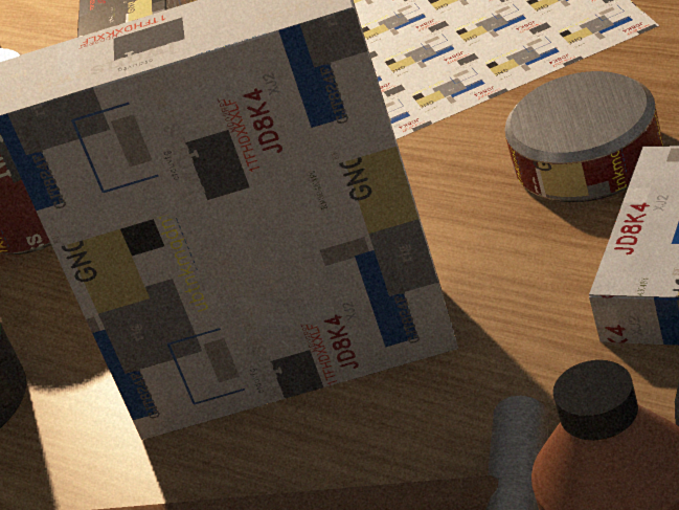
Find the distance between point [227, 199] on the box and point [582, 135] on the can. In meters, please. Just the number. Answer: 0.231
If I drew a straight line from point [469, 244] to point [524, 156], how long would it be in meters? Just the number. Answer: 0.058
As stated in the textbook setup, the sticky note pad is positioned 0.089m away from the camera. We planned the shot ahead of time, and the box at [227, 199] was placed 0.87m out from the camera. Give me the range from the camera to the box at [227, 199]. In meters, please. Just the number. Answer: 0.87
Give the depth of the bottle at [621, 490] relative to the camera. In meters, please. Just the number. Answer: 0.685
